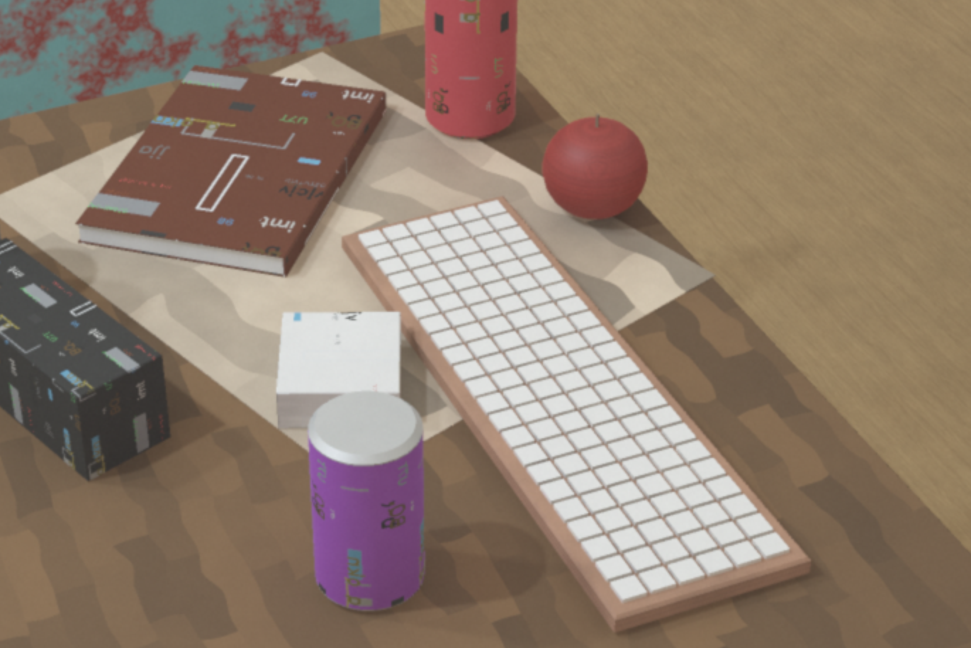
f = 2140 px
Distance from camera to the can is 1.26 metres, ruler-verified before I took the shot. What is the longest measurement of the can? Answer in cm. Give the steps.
Distance ≈ 126.0 cm (given)
Endpoints: (365, 392), (365, 610)
Size in pixels = 610 - 392 = 218 px
Actual size = distance · size in pixels / focal length = 126.0 · 218 / 2140 = 12.8 cm
